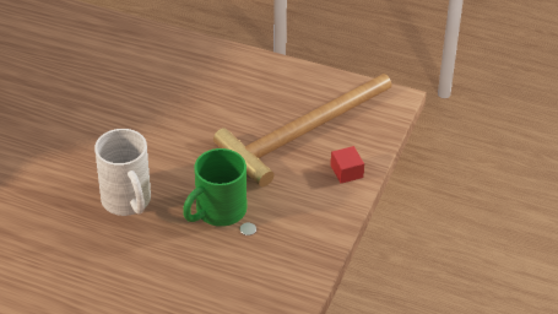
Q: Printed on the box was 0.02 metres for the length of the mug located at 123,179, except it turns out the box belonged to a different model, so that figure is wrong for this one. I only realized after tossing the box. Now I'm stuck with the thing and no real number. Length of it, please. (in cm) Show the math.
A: Depth ≈ 180.5 cm
Endpoints: (119, 129), (127, 215)
Size in the image = √((127 − 119)² + (215 − 129)²) = 86 px
Focal length ≈ 1310 px
Real size = depth × size in the image ÷ focal length = 180.5 × 86 ÷ 1310 = 11.8 cm
